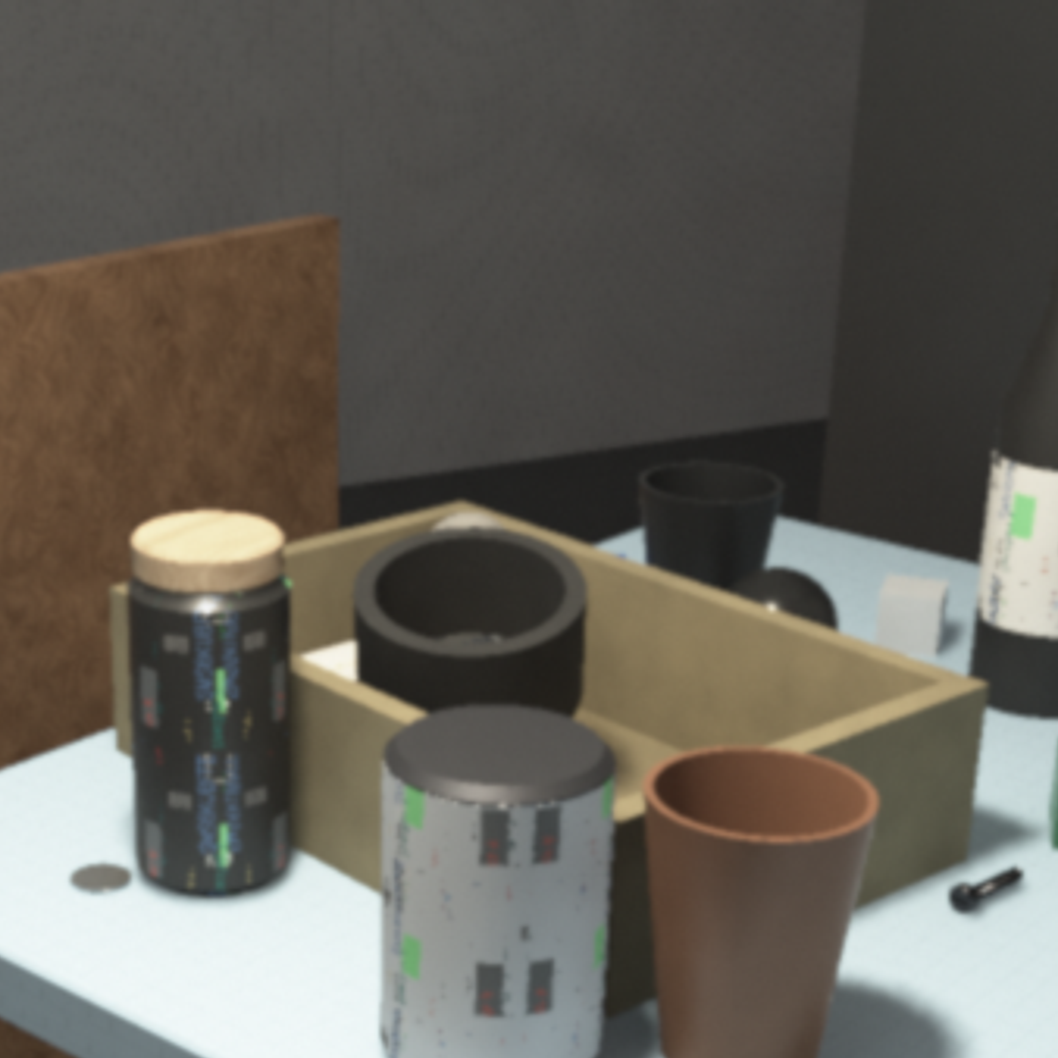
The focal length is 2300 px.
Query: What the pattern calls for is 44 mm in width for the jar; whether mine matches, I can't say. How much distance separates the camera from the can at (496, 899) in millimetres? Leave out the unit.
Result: 711
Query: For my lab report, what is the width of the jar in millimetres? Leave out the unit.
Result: 57
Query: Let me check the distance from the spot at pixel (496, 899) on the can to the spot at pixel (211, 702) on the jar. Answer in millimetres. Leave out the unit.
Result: 169
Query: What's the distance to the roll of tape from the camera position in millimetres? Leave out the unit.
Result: 958
